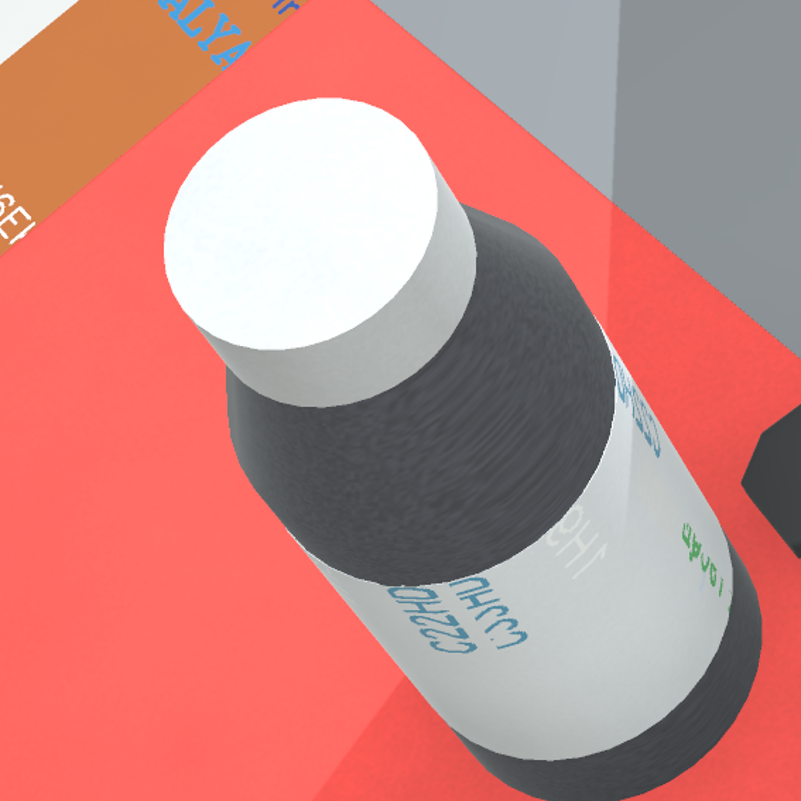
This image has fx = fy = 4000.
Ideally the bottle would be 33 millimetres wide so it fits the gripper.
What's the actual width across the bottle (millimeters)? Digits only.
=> 41
